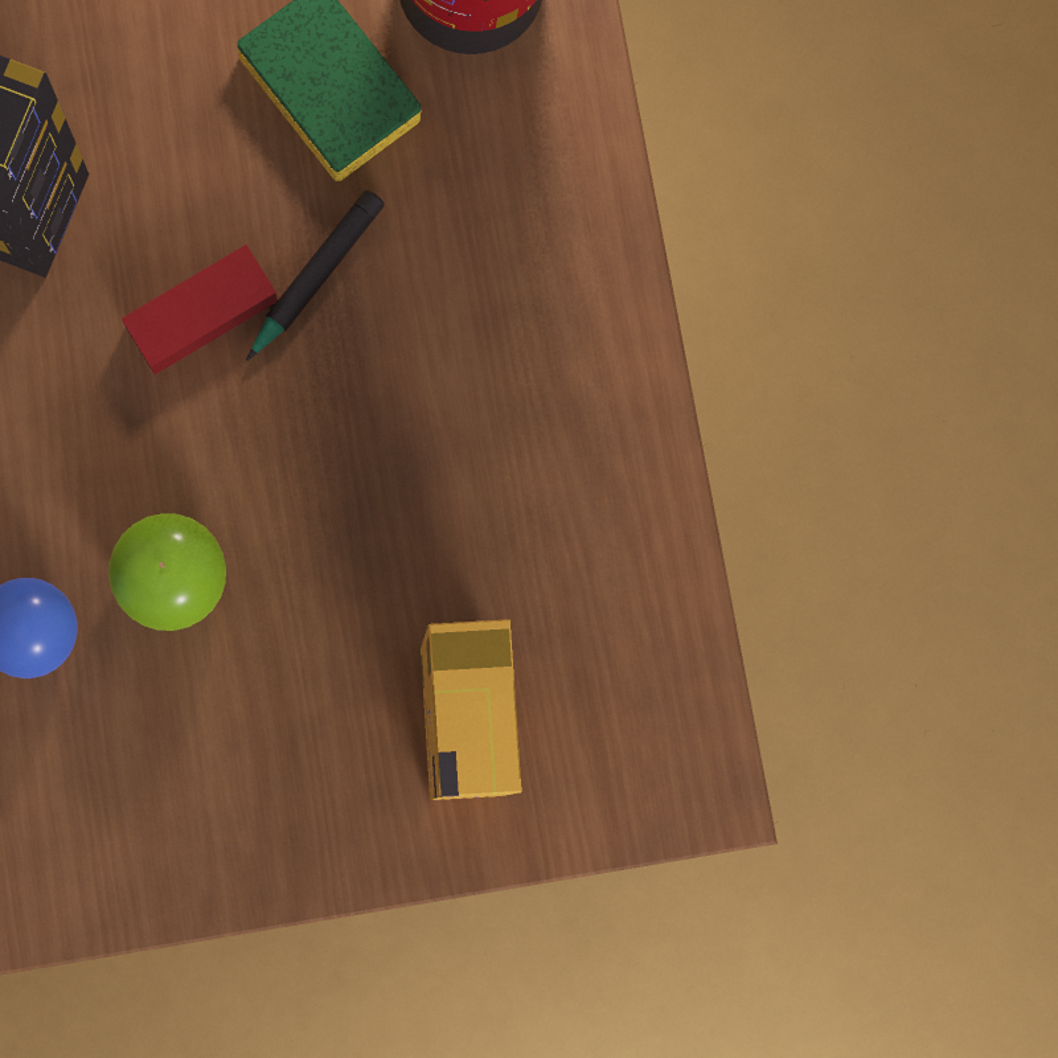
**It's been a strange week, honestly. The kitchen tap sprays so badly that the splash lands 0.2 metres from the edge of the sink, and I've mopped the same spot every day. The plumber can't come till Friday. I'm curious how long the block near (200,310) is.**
0.08 metres

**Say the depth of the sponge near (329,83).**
1.32 metres

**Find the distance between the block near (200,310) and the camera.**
1.31 metres

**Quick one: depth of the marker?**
1.32 metres

